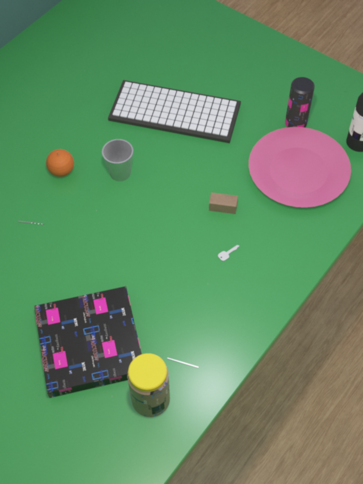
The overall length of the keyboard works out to 0.3 m.
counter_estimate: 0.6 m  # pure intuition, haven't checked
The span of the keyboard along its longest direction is 0.3 m.
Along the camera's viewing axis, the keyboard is 1.8 m out.
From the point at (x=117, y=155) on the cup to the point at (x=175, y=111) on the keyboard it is 0.2 m.
